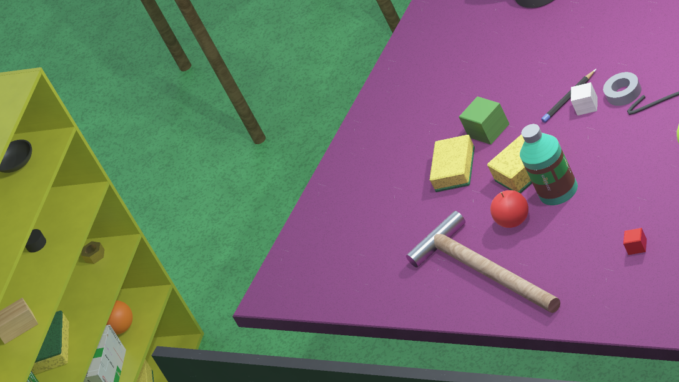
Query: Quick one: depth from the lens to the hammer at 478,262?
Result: 4.36 m
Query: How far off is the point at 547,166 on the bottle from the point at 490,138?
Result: 0.23 m
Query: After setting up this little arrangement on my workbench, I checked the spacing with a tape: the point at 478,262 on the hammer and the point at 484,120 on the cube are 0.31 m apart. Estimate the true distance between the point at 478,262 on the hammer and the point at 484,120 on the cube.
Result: 0.31 m
